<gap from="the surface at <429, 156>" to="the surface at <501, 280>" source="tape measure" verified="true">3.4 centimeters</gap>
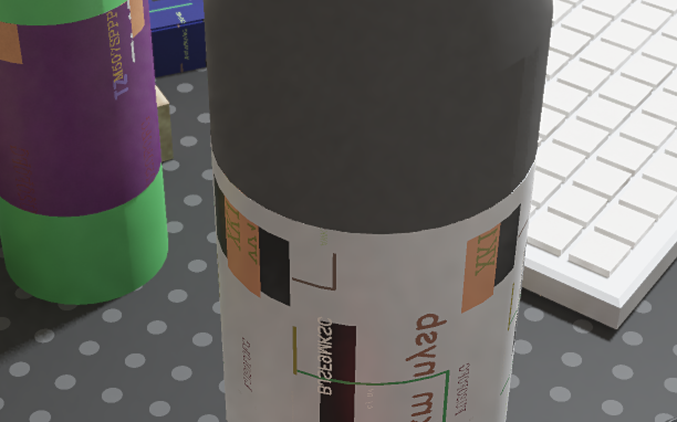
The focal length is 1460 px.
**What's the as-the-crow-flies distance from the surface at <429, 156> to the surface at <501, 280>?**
3.4 centimeters.

